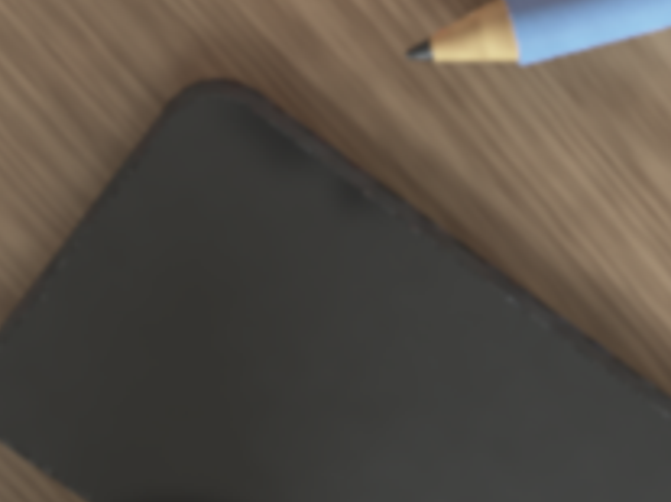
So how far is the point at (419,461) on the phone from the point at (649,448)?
I'd say 1.5 inches.
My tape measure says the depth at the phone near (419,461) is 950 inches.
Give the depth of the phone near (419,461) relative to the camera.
About 9.4 inches, going by the photo. Is 950 inches a typo?
